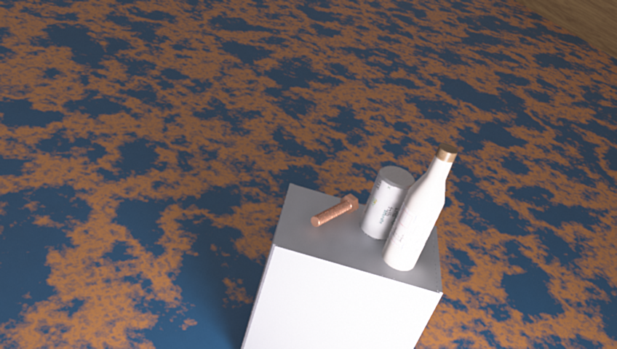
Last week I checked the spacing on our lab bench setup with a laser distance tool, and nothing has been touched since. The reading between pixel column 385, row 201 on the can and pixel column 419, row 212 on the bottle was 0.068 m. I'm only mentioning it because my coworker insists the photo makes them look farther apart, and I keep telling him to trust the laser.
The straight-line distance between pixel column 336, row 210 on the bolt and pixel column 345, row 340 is 0.189 m.
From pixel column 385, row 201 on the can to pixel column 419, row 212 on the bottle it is 0.068 m.
